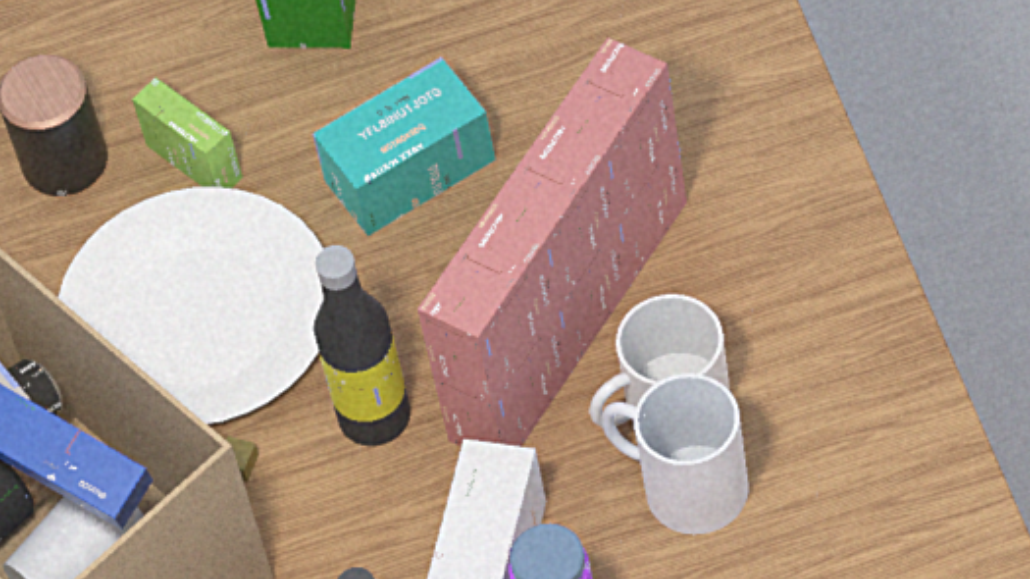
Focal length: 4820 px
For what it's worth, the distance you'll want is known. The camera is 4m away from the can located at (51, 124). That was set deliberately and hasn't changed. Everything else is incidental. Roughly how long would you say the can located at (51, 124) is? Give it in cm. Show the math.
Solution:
Distance = 400.0 cm (your figure)
Edges: (29, 57), (76, 192)
Size in pixels = √((76 - 29)² + (192 - 57)²) = 143 px
Physical size = distance × size in pixels / focal length = 400.0 × 143 / 4820 = 11.9 cm
